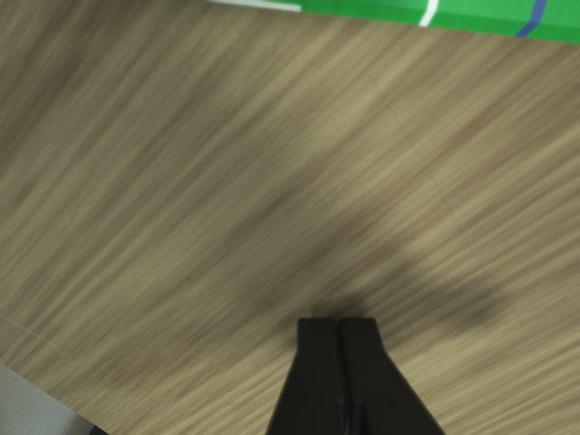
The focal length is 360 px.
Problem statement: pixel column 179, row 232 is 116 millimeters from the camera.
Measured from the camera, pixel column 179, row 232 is 116 millimeters away.
